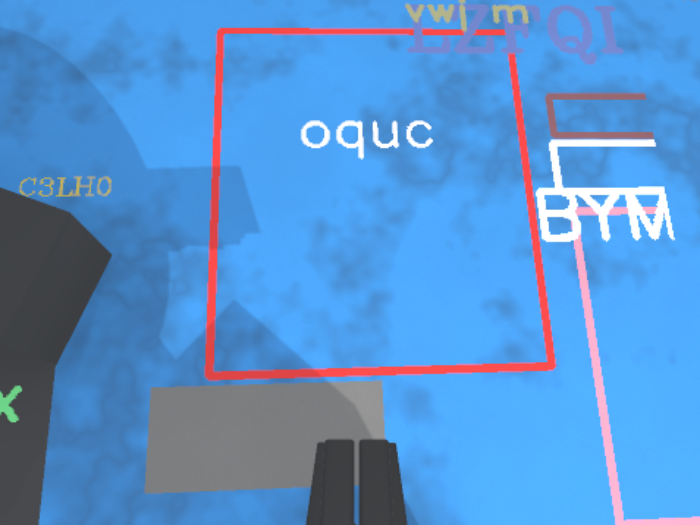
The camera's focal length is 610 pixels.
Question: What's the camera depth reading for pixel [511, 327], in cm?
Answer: It's about 24 cm away.

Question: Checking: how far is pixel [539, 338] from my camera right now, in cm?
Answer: About 24 cm from the camera.

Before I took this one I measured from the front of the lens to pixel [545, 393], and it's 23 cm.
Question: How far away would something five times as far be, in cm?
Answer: That would be 115 cm.

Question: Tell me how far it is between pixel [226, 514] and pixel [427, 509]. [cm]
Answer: It comes to 7 cm.

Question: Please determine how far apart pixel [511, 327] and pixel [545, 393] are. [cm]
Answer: Straight line: 3 cm.

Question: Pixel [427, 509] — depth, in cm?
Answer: It's 22 cm away.

